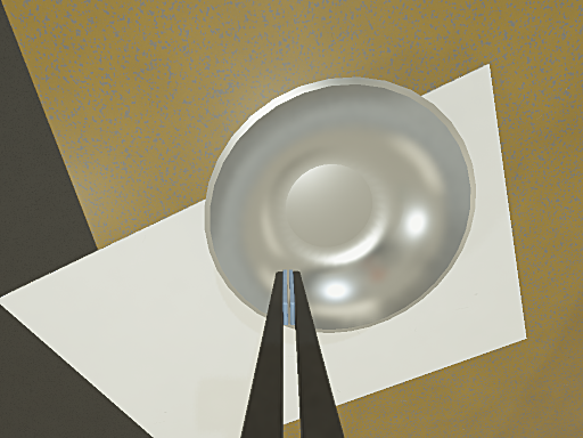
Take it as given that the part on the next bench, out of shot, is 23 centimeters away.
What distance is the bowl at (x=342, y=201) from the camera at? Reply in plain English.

Approximately 18.1 centimeters.

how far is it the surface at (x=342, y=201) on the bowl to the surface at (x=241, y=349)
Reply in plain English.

~16.3 centimeters

